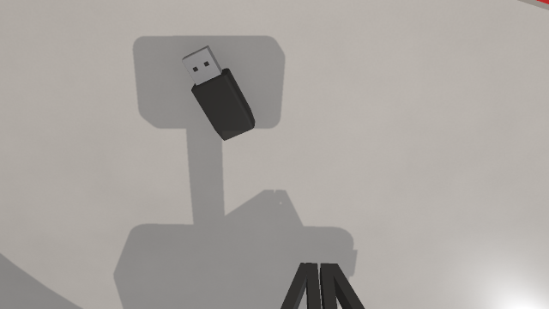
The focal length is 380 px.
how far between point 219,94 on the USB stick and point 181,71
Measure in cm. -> 2.1 centimeters
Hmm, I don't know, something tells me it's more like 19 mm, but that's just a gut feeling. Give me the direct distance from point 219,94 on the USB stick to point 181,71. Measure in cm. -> 2.1 centimeters
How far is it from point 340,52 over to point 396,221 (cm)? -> 9.8 centimeters
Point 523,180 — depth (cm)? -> 19 centimeters
